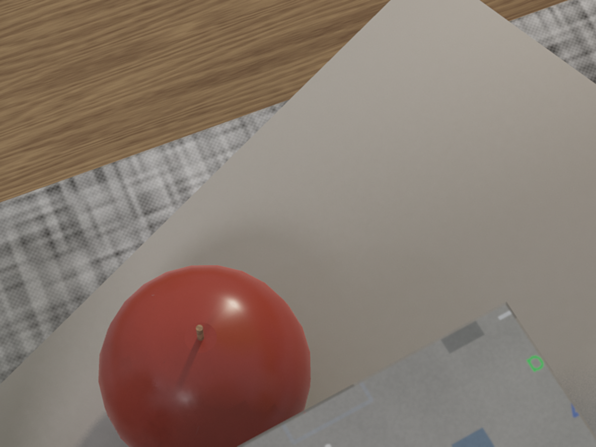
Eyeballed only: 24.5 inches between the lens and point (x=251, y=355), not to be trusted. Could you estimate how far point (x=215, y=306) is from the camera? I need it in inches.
21.5
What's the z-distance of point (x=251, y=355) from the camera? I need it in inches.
21.3
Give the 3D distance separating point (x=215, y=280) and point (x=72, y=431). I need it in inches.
4
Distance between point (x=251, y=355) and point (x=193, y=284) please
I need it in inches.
1.5
